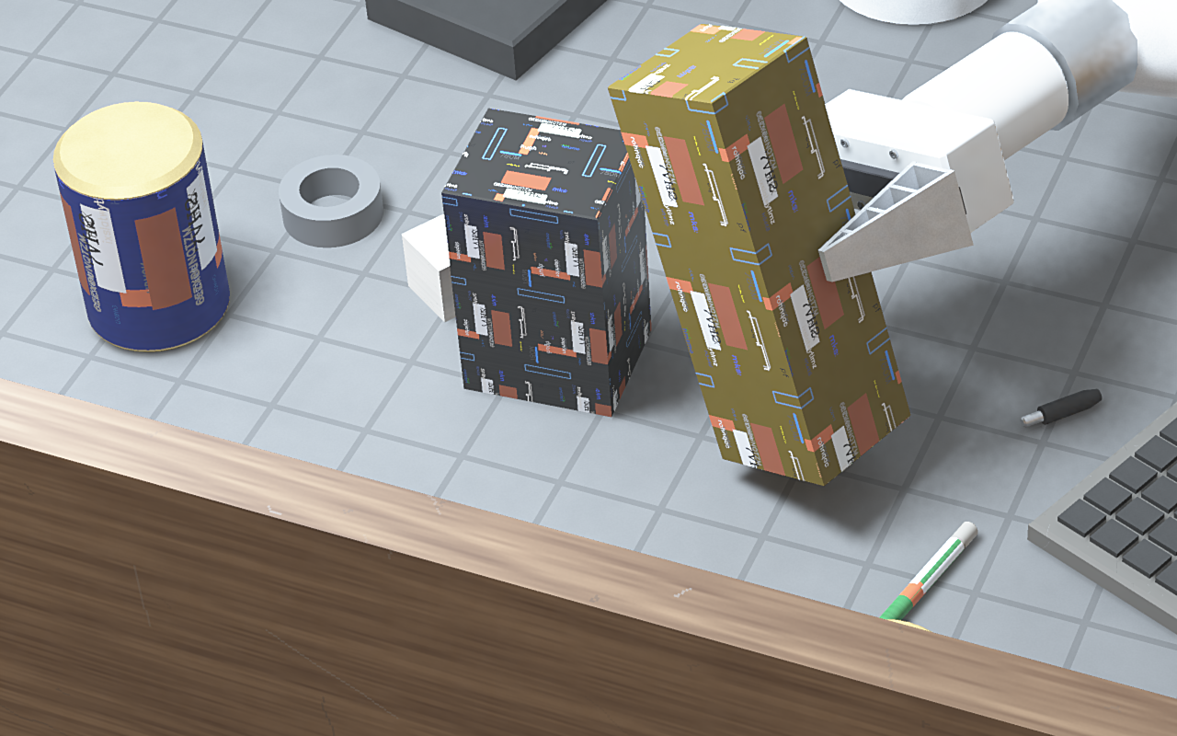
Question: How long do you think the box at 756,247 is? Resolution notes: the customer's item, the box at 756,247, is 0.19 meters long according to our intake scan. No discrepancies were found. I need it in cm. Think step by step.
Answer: Real size ~ 19.0 cm (as stated)
Answer: 19.0 cm
